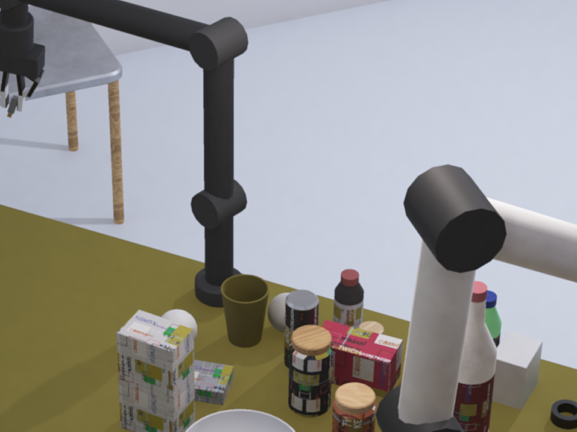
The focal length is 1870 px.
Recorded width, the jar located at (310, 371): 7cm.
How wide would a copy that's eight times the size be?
Going by the figure you gave, it's 56cm.

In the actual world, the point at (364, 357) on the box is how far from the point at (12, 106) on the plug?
92cm

